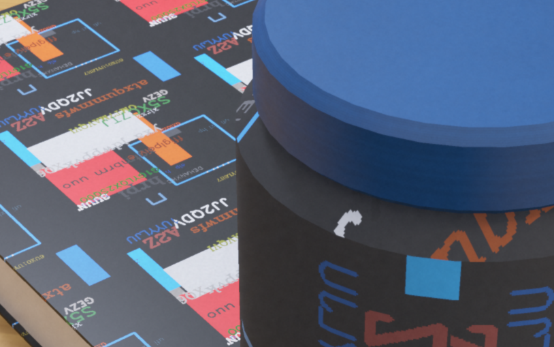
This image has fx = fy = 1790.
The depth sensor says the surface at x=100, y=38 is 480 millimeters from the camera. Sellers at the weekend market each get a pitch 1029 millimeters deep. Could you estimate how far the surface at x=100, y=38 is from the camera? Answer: 480 millimeters
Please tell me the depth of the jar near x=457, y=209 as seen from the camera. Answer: 260 millimeters
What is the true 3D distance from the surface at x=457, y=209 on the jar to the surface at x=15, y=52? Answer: 238 millimeters
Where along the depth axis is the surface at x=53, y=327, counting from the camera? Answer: 397 millimeters
